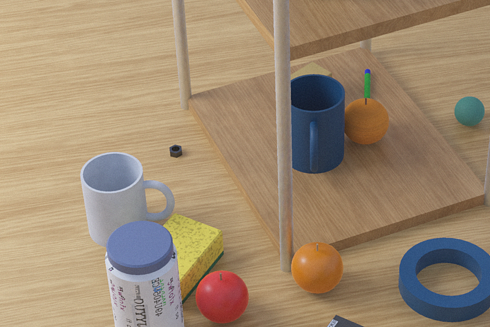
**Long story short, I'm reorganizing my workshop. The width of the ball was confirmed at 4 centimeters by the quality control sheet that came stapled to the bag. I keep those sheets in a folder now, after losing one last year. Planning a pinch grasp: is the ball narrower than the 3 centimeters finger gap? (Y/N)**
N

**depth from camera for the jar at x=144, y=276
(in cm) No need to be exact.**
141 centimeters

